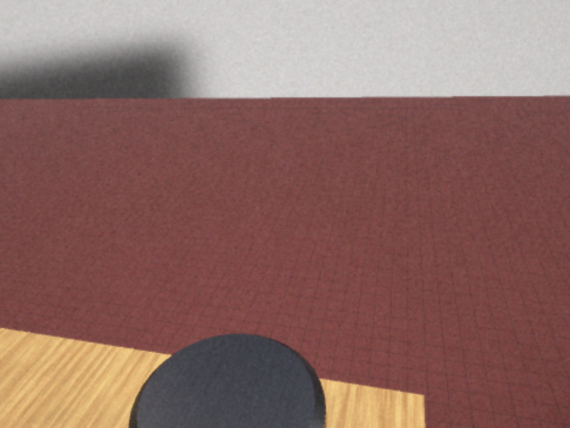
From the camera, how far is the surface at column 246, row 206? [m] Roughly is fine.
2.5
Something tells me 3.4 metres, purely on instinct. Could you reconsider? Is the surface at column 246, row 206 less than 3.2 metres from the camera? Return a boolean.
True
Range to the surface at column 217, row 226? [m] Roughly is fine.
2.3
